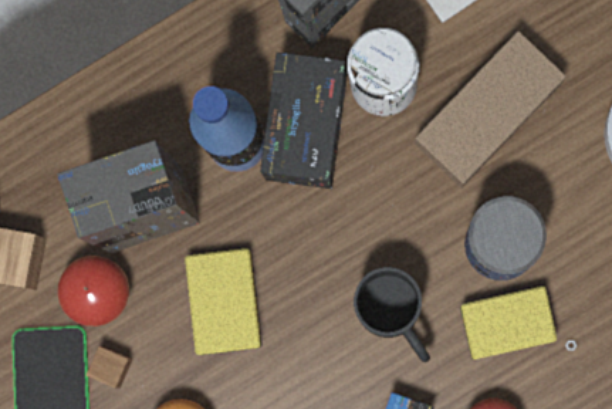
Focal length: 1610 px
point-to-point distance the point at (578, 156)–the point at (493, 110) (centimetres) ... 11
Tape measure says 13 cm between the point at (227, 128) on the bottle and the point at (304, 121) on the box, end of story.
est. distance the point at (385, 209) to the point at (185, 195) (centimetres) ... 22
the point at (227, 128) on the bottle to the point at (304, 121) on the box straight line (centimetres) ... 13
